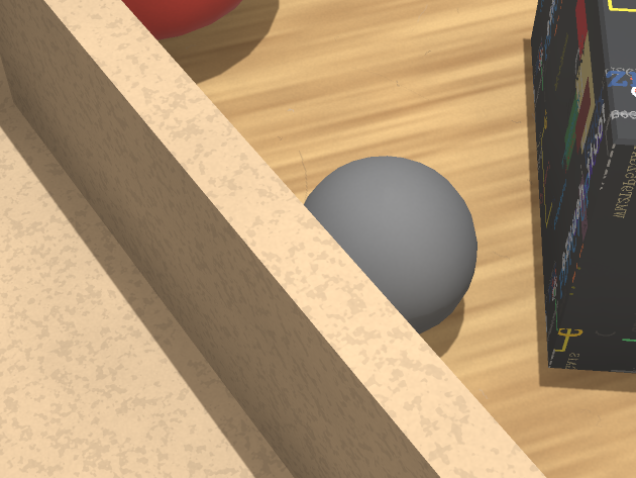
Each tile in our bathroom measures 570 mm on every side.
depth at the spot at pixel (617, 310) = 262 mm
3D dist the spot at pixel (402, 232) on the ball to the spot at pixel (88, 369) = 81 mm
